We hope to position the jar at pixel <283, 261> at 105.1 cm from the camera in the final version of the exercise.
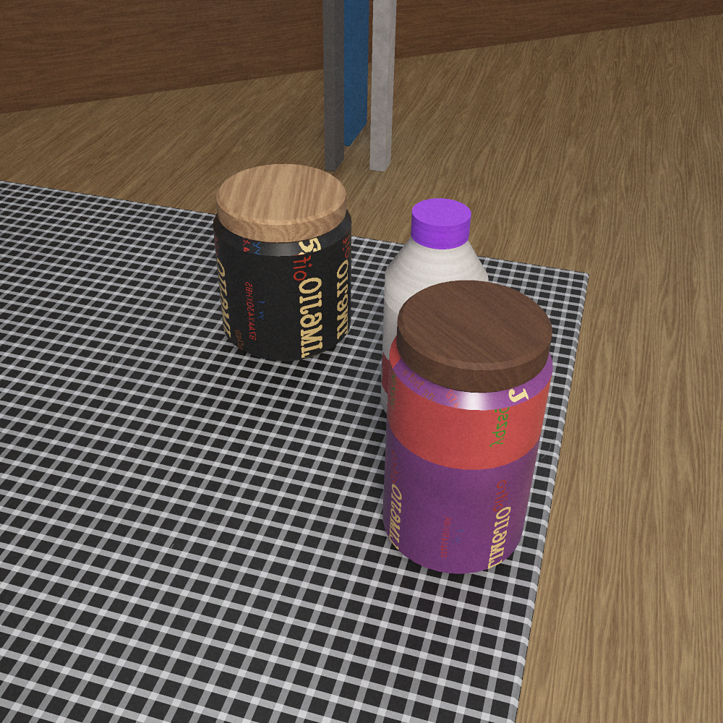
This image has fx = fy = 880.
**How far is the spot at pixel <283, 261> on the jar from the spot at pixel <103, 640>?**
22.3 cm

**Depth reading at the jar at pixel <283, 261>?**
49.7 cm

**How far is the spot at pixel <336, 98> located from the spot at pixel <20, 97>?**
116.1 cm

